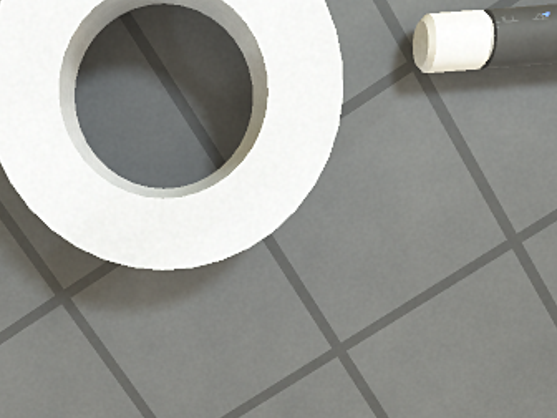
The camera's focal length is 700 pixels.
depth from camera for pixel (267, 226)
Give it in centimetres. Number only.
11.2

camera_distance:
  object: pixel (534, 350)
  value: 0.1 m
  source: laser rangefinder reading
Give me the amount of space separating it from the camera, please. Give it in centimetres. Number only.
10

